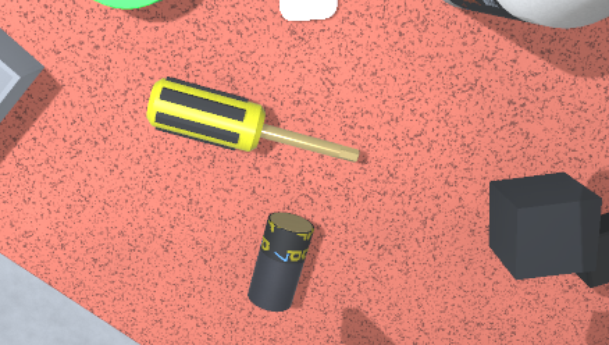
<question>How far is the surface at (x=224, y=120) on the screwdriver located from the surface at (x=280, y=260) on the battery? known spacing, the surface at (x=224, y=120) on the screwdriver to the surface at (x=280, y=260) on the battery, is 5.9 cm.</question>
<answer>5.9 cm</answer>
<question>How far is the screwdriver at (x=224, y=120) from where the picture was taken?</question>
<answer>Roughly 20.7 cm</answer>
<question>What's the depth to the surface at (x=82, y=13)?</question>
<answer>Roughly 21 cm</answer>
